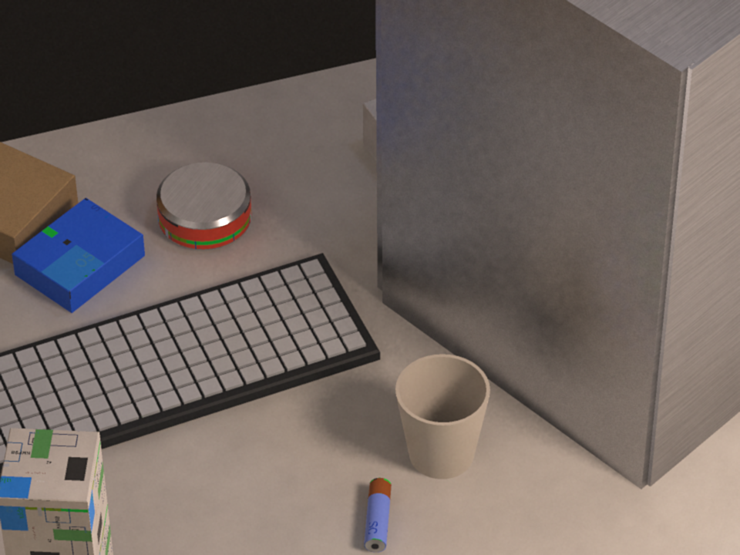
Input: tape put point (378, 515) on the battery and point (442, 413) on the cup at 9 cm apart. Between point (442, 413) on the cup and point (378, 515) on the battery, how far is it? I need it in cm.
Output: 9 cm
